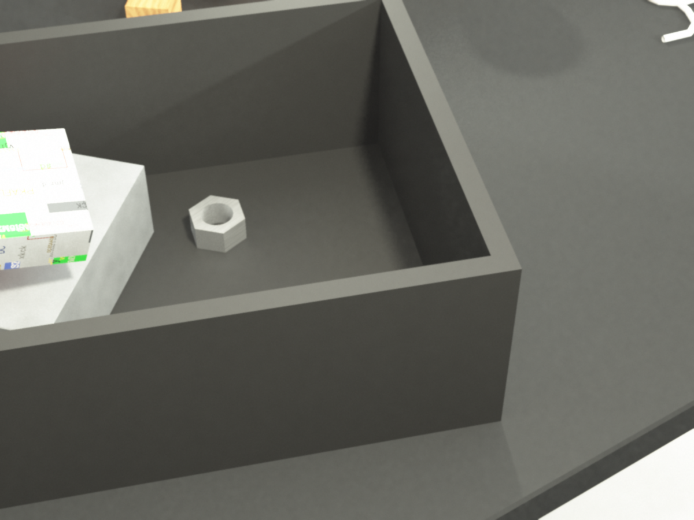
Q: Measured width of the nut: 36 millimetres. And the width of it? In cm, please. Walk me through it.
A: True span ~ 3.6 cm (your figure)
So the width is 3.6 cm.
